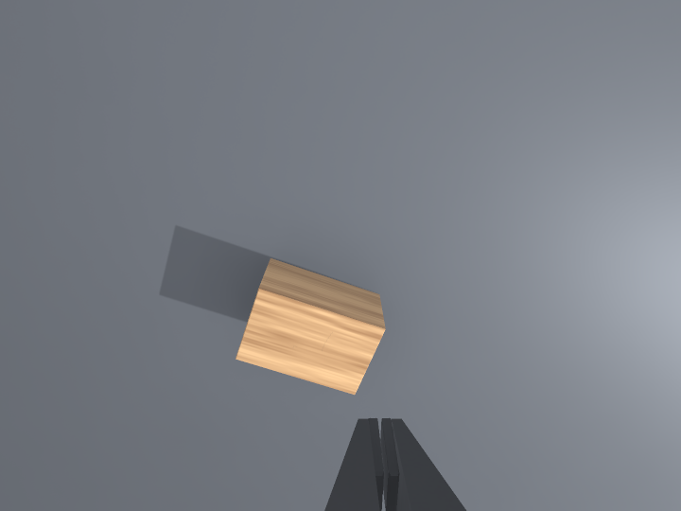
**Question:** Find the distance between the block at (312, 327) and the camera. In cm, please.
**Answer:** 19.5cm

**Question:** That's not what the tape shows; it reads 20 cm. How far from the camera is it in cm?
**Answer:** 20cm

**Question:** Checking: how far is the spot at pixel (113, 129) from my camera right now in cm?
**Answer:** 20.2cm

